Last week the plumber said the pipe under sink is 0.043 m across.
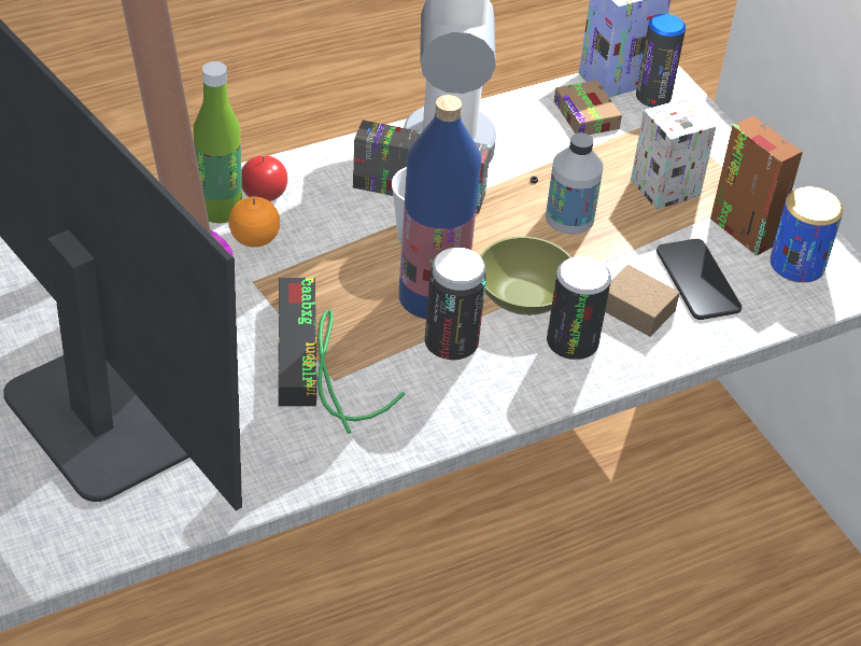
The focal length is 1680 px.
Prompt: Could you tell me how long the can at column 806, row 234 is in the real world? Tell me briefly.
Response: Around 0.13 m long.

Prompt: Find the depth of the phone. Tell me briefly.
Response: Looks like 2.2 m.

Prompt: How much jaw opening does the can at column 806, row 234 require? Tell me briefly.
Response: 0.07 m, roughly.

